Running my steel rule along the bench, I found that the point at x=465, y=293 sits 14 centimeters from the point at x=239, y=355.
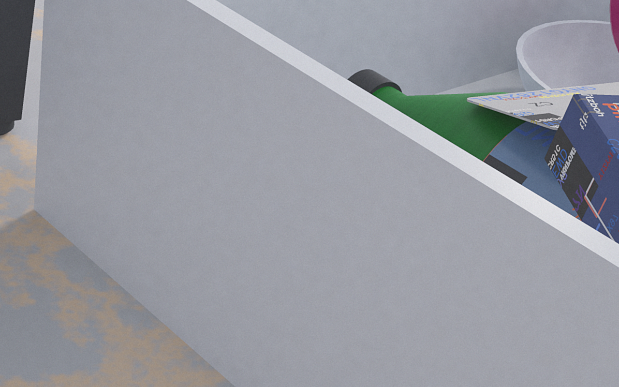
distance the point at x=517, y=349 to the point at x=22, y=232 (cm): 29
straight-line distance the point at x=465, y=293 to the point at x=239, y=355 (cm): 14
